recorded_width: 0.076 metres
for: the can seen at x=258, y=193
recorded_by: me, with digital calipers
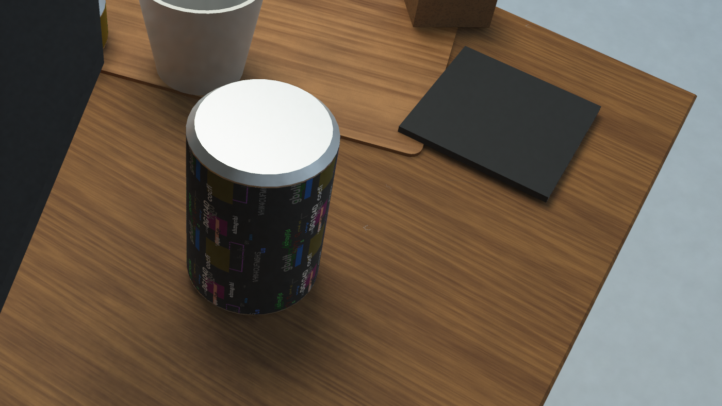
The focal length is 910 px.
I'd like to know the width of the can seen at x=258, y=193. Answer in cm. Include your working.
Actual span ≈ 7.6 cm (your figure)
There's nothing to calculate: the width is 7.6 cm.
